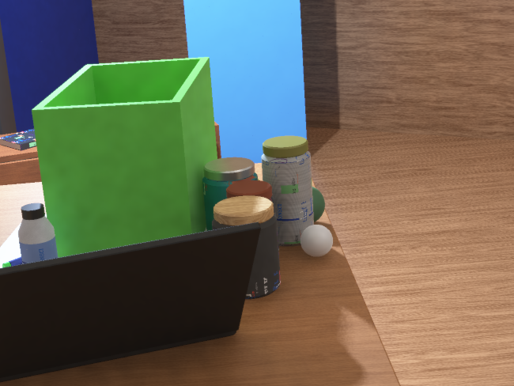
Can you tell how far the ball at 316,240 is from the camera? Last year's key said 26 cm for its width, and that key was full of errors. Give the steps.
Actual size ≈ 4.1 cm
Edge pixels: (300, 240), (332, 240)
Size in the image = 332 - 300 = 32 px
Focal length ≈ 990 px
Depth = focal length · actual size / size in the image = 990 · 4.1 / 32 = 126.8 cm
